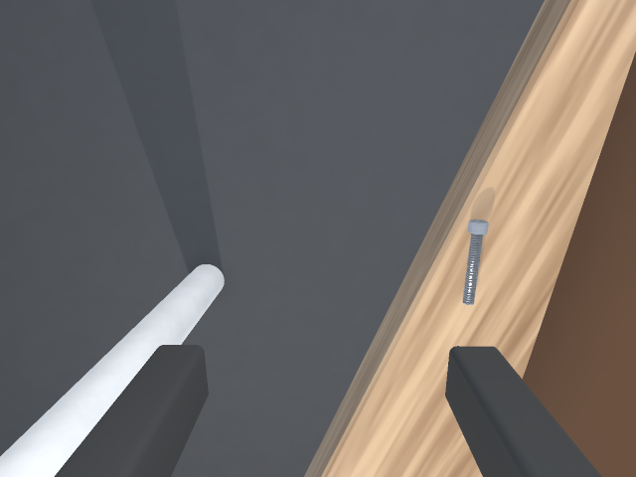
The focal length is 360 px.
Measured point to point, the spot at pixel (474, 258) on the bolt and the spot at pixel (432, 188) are 77.1 cm apart.
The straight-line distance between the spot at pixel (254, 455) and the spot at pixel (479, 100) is 118.9 cm.
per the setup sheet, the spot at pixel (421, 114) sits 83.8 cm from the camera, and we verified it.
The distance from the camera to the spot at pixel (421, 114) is 83.8 cm.
